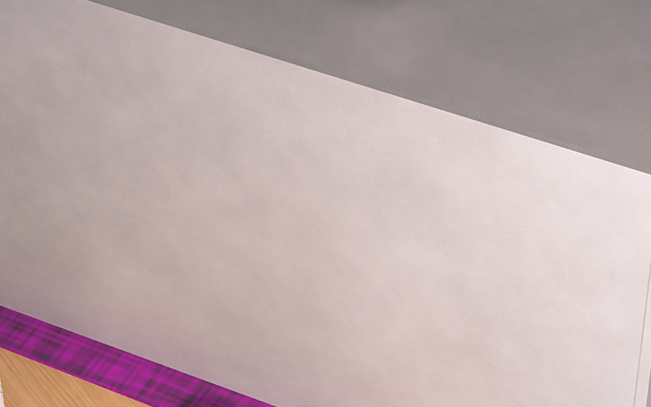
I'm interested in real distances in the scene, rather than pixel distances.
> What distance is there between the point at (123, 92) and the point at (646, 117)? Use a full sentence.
The point at (123, 92) and the point at (646, 117) are 0.291 m apart.
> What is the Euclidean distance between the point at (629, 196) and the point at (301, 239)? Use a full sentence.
The direct distance between the point at (629, 196) and the point at (301, 239) works out to 0.21 m.
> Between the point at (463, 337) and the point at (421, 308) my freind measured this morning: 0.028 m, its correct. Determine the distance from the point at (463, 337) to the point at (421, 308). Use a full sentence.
The vector from the point at (463, 337) to the point at (421, 308) has a length of 0.028 m.
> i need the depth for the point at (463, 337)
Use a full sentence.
The point at (463, 337) has a depth from the camera of 1.25 m.
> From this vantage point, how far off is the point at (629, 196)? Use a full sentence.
The z-distance from the camera to the point at (629, 196) is 1.128 m.
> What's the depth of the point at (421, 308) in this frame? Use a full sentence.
In camera coordinates, the point at (421, 308) has a depth of 1.251 m.
